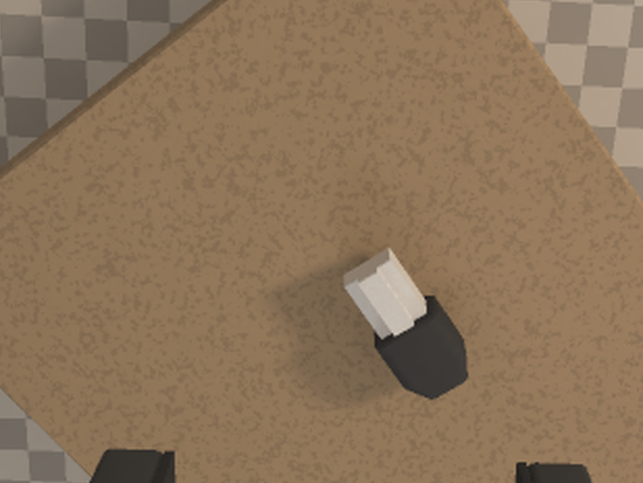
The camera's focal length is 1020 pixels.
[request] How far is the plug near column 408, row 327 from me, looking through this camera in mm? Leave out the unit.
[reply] 216
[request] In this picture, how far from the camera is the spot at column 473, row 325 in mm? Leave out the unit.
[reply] 229
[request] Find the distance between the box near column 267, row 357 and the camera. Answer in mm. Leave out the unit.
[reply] 233
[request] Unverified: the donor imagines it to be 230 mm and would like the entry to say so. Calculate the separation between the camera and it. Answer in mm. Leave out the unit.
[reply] 233
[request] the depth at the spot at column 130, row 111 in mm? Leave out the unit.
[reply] 212
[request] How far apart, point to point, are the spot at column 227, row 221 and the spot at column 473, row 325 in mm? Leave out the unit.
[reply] 60
